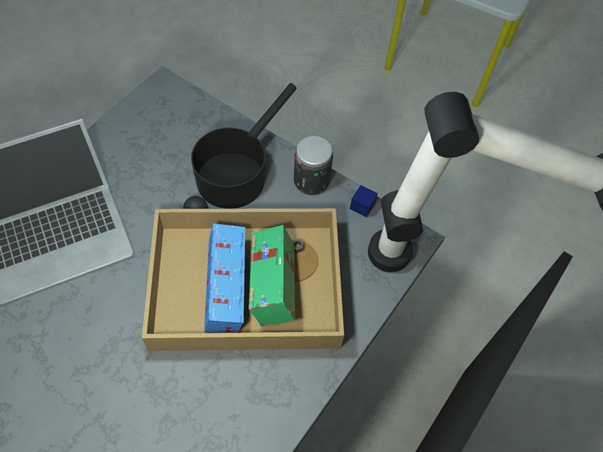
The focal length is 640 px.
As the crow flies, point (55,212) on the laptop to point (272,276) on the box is 55 centimetres.
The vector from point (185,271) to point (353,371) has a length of 75 centimetres.
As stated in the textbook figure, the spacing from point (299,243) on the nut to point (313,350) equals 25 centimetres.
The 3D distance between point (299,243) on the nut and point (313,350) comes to 25 centimetres.
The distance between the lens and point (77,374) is 128 centimetres.
